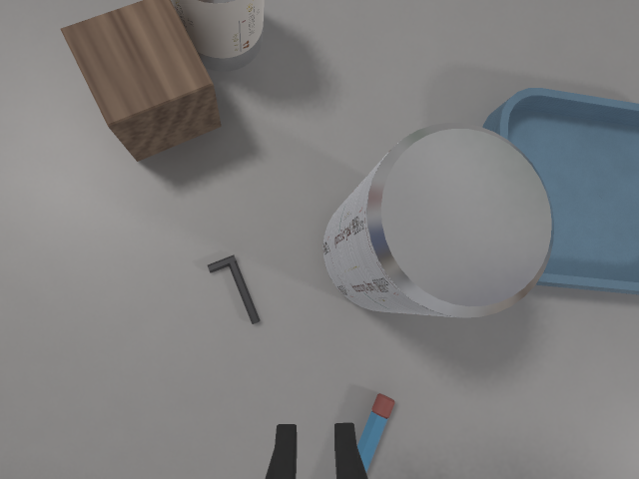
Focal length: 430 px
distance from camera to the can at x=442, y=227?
Measured from the camera, the can at x=442, y=227 is 0.156 m away.
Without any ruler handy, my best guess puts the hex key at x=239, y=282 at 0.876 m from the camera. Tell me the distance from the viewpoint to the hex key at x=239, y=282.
The hex key at x=239, y=282 has a depth from the camera of 0.246 m.
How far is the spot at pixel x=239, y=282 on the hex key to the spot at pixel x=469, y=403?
The direct distance between the spot at pixel x=239, y=282 on the hex key and the spot at pixel x=469, y=403 works out to 0.155 m.
